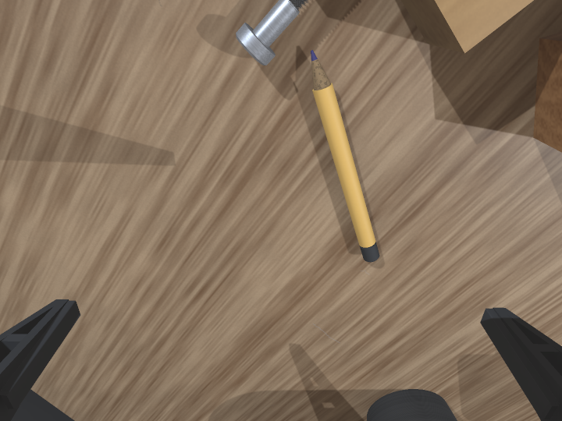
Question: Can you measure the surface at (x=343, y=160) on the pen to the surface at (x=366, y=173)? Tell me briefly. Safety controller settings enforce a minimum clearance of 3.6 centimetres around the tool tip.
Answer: Roughly 1.8 centimetres in a straight line.

